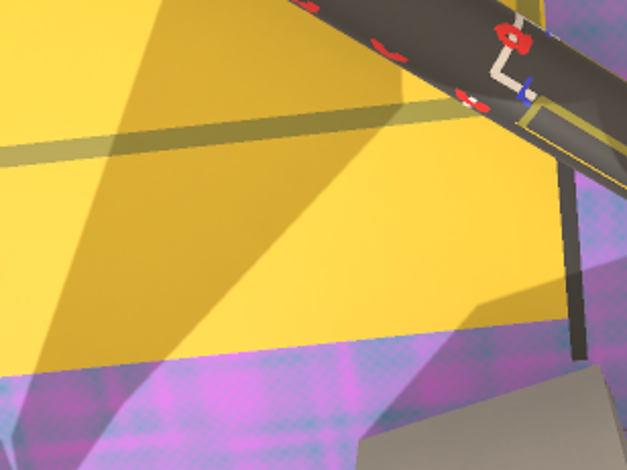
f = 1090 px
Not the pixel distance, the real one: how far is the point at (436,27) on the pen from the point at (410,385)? 4.6 cm.
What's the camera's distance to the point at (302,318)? 12.6 cm.
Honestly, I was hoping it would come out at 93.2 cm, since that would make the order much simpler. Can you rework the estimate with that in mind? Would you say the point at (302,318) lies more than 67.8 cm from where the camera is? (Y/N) N.
